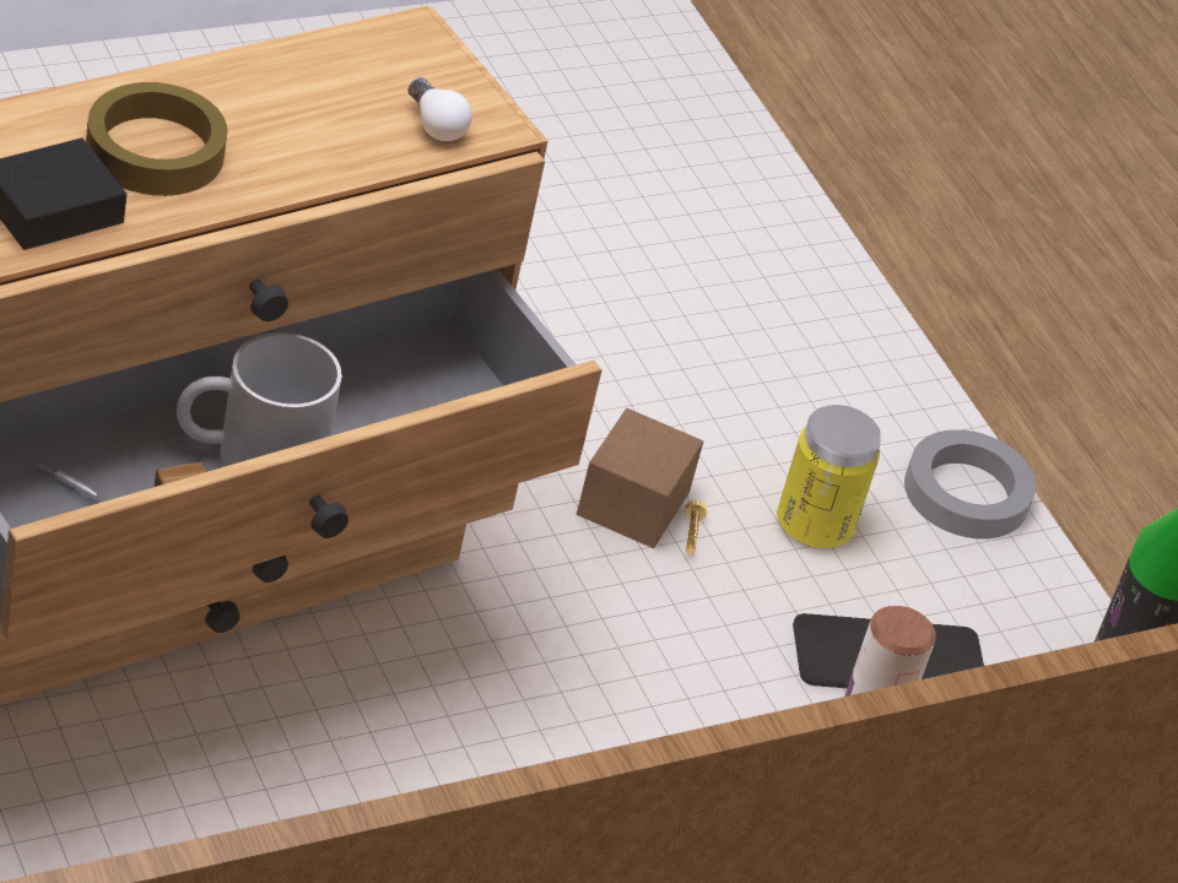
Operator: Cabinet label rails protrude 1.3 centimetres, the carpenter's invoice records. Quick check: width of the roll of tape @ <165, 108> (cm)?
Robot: 10
